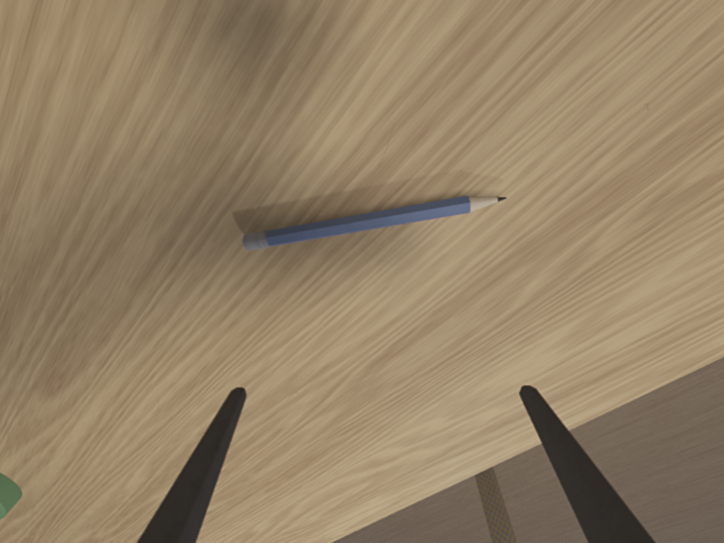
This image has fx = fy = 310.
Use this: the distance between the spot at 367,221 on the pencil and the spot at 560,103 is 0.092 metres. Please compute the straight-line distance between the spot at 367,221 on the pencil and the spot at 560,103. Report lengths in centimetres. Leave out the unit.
9.2

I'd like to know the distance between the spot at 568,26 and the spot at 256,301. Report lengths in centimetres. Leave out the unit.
18.6

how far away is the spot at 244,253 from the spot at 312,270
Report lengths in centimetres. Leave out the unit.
3.6

